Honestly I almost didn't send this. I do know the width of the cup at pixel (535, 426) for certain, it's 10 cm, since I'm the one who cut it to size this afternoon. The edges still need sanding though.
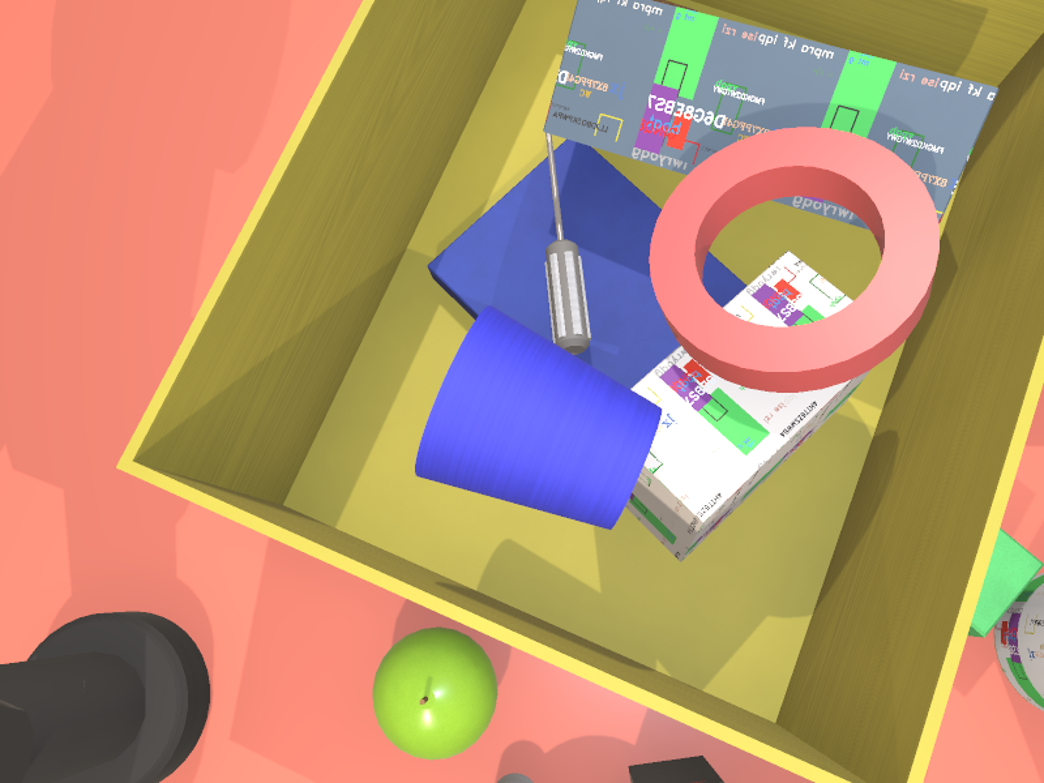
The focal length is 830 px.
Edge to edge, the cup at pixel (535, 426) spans 10 cm.
